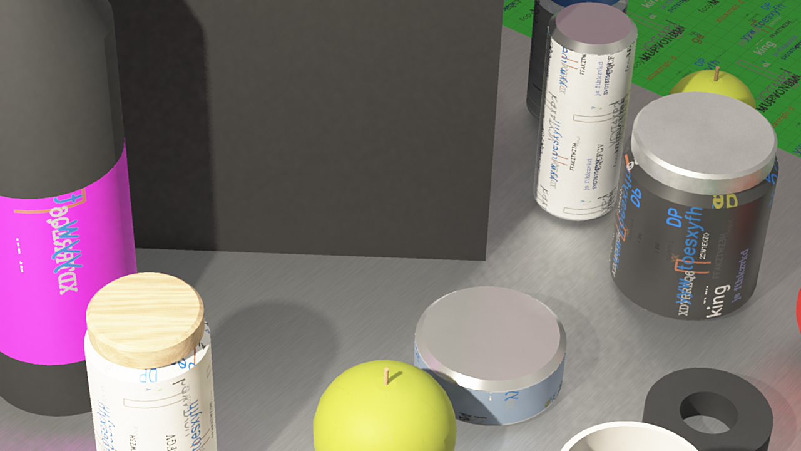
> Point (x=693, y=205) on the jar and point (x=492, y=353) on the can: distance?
14 centimeters
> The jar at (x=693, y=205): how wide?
8.7 centimeters
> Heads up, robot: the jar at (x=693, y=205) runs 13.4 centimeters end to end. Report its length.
13.4 centimeters
